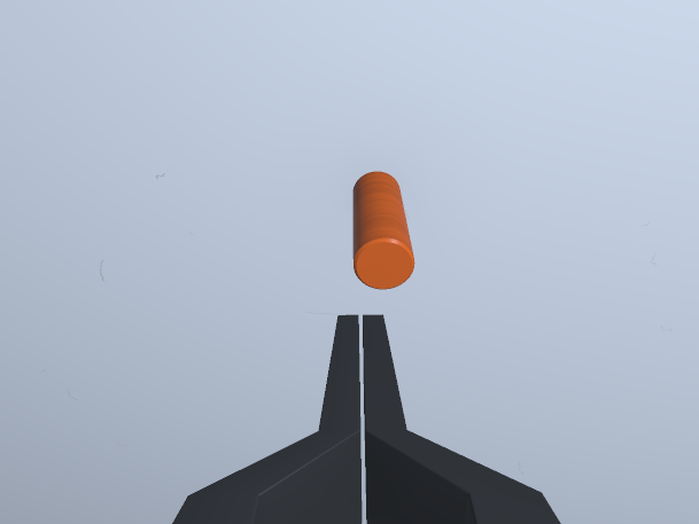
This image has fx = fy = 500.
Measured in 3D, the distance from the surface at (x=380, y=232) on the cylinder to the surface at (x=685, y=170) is 11.5 cm.
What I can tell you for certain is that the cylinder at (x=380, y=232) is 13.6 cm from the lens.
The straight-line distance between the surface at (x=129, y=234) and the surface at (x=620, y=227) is 18.1 cm.
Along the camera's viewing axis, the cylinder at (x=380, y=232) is 13.6 cm out.
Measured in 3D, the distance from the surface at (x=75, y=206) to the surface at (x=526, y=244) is 16.5 cm.
